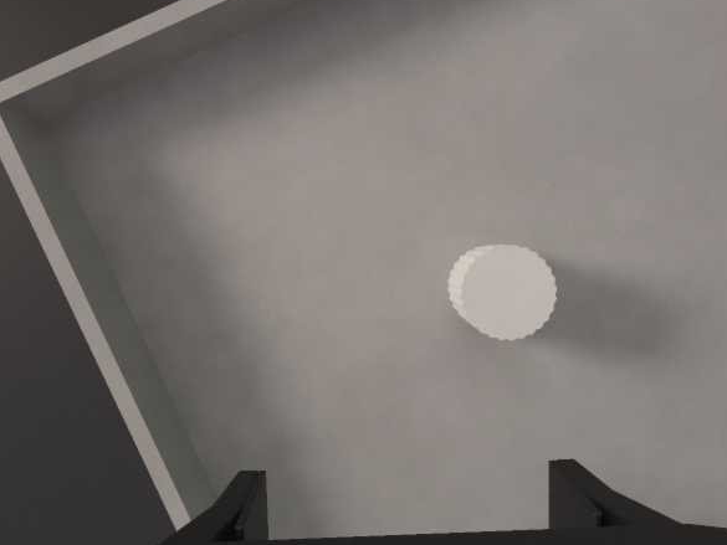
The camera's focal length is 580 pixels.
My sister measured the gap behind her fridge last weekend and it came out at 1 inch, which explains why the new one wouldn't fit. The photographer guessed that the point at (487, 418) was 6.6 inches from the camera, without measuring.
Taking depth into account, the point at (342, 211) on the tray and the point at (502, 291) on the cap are 2.5 inches apart.
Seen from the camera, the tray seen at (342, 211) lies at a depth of 8 inches.
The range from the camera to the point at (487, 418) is 8.1 inches.
